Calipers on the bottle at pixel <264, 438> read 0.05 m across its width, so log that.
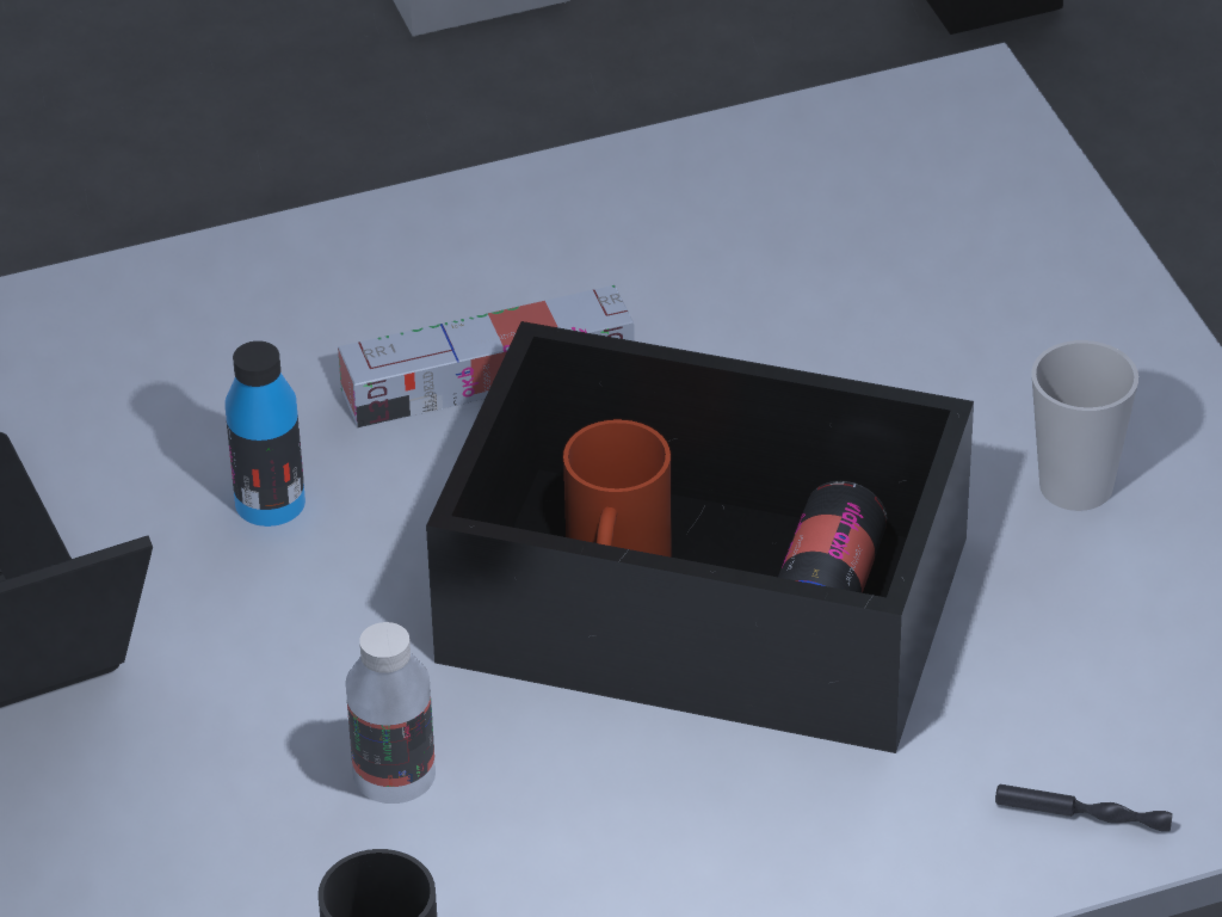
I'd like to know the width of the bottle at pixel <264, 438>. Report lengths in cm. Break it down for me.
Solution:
True size ~ 5.0 cm, as given
No estimate is needed, so the answer is 5.0 cm.
